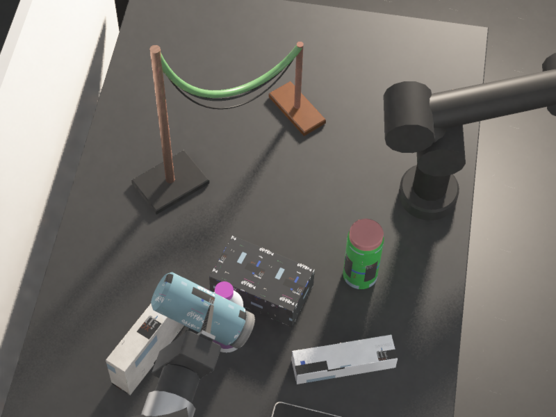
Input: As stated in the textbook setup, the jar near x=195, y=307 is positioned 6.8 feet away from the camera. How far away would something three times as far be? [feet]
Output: 20.4 feet.
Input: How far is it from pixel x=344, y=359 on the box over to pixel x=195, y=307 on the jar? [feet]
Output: 1.3 feet.
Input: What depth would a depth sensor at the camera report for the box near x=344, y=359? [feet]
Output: 7.6 feet.
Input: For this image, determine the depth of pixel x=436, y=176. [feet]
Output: 8.1 feet.
